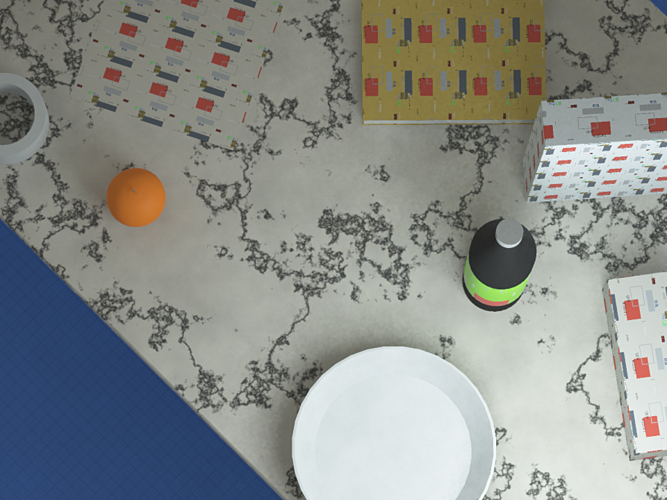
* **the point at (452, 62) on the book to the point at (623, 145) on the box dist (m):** 0.4
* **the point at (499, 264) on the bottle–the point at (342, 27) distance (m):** 0.4
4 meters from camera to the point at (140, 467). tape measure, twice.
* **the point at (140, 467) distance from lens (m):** 4
